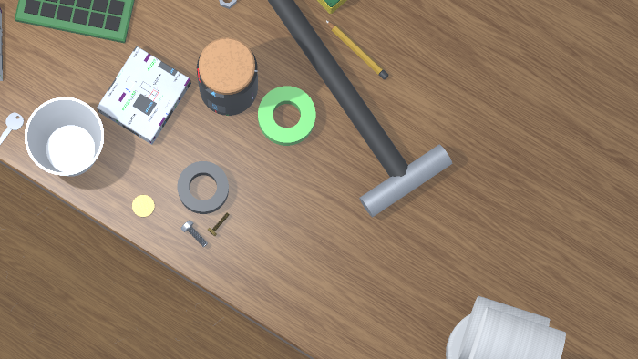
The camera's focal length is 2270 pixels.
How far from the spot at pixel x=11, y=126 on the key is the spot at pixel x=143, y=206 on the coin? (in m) about 0.18 m
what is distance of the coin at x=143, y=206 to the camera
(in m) about 2.58 m
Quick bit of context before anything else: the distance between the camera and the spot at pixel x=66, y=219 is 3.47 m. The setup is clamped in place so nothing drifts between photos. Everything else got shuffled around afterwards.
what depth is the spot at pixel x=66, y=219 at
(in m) 3.47 m
